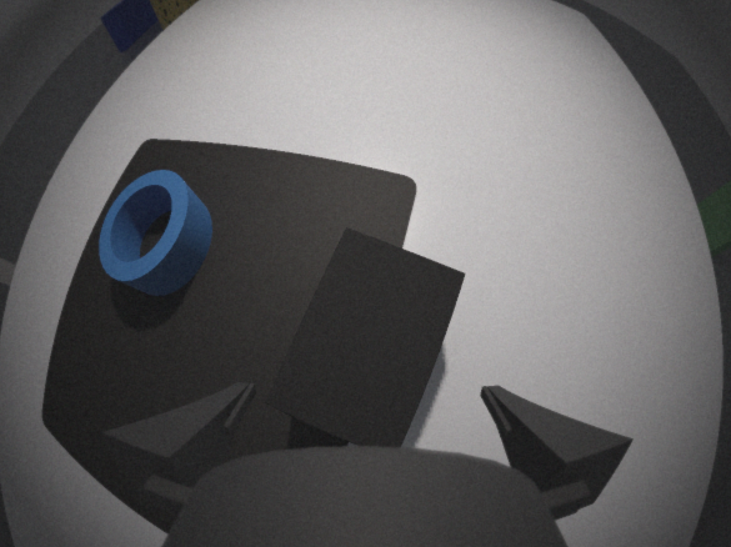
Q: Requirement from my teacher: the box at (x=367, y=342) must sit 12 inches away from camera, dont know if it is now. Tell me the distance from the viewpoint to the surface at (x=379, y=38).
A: roughly 14.4 inches
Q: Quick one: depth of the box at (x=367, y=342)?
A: roughly 6.2 inches
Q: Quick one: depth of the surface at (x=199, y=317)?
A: roughly 9.2 inches
